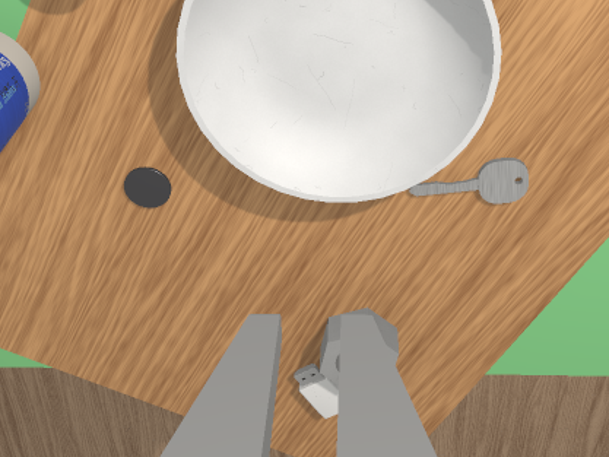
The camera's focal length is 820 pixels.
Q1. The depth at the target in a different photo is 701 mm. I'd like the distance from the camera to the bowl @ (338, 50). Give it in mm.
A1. 353 mm

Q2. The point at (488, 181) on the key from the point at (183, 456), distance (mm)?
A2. 275 mm

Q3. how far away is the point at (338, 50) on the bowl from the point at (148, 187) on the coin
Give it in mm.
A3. 117 mm

